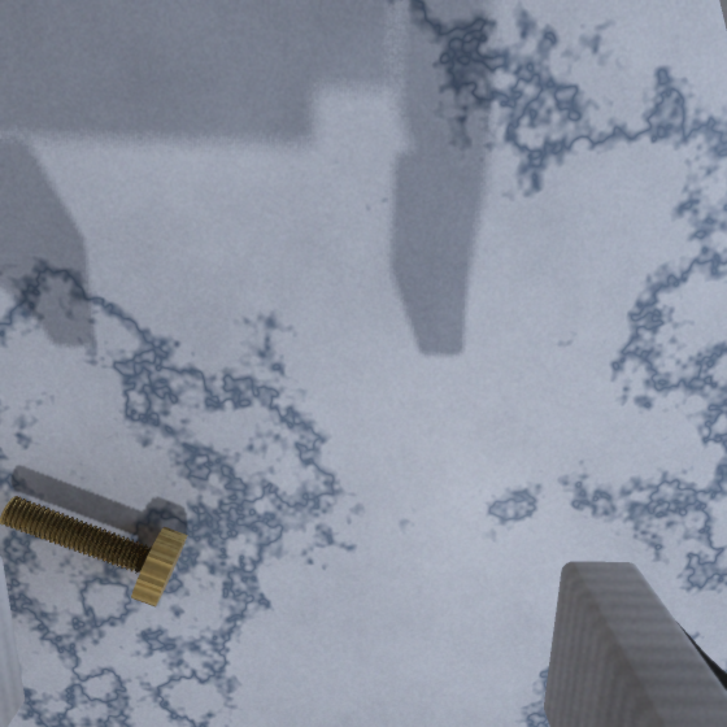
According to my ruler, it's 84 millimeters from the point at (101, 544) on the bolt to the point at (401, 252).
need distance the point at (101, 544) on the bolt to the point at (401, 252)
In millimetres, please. I get 84 millimeters.
